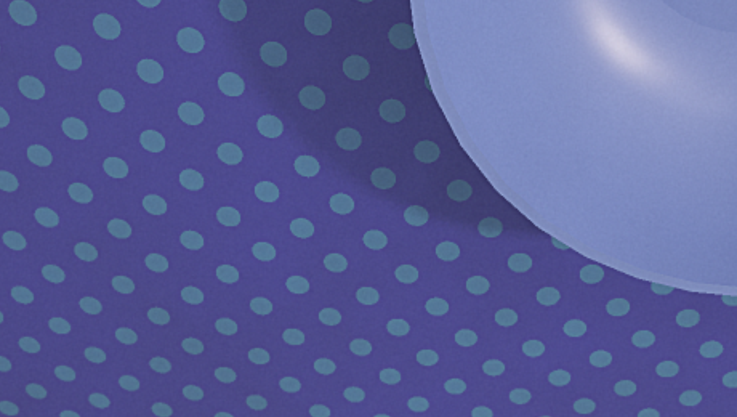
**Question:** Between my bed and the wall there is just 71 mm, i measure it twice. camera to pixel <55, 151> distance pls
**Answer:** 298 mm.

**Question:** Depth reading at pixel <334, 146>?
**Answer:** 284 mm.

